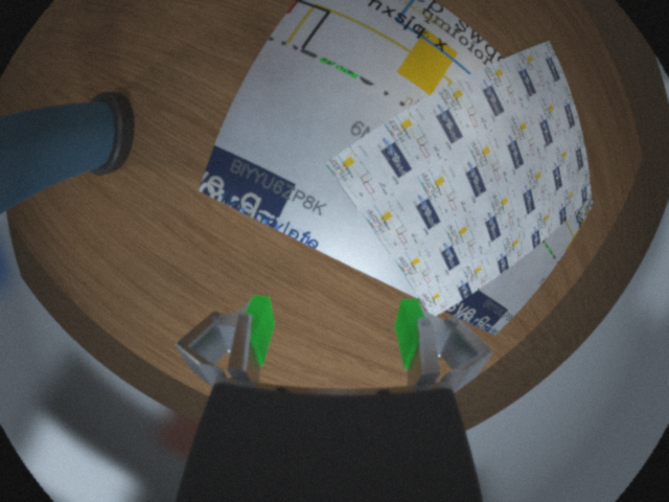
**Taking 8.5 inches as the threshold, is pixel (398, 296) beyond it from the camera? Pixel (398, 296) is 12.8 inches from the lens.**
yes

